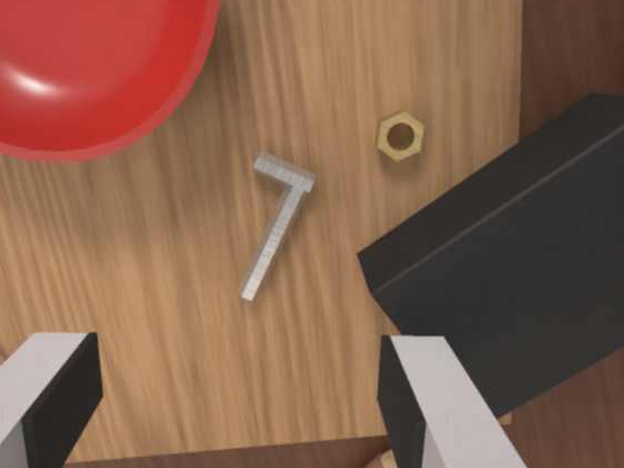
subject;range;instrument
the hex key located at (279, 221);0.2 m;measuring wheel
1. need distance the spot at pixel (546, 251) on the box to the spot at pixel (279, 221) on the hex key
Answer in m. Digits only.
0.092
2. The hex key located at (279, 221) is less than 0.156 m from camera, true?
No.
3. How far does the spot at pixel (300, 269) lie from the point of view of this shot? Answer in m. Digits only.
0.215
